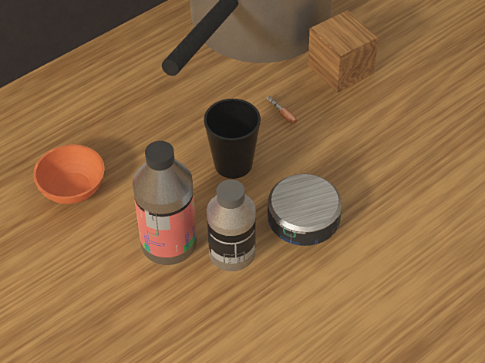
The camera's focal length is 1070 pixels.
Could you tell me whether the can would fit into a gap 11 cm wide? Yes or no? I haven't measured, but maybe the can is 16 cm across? Yes
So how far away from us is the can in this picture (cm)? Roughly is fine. 121 cm
